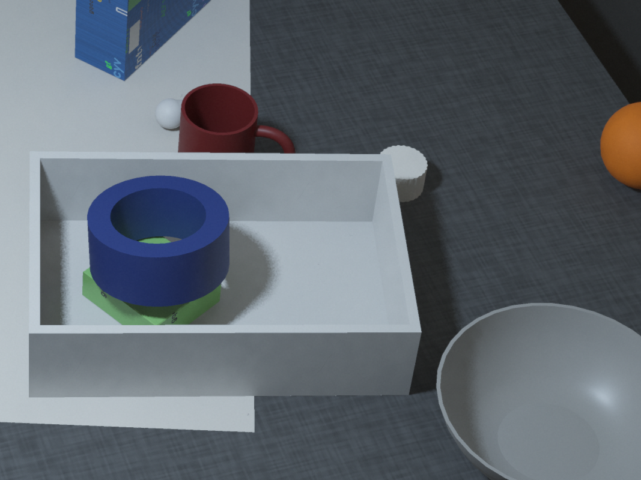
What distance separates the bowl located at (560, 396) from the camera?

Somewhere near 166 centimetres.

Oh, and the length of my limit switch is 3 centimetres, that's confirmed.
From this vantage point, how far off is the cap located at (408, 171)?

179 centimetres from the camera.

